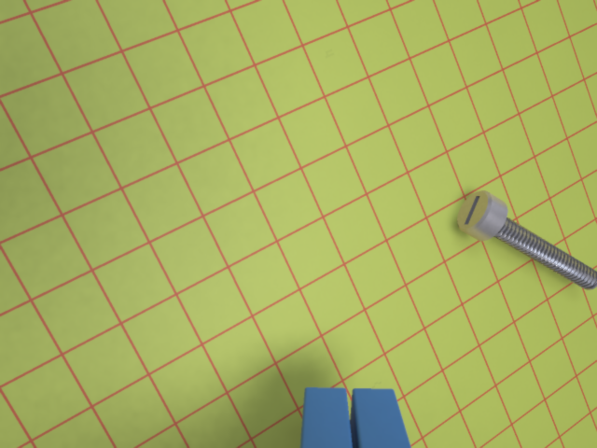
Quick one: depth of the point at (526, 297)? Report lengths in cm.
About 14.2 centimeters.
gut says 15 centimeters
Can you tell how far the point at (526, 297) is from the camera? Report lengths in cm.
About 14.2 centimeters.
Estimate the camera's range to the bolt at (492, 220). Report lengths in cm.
About 12.4 centimeters.
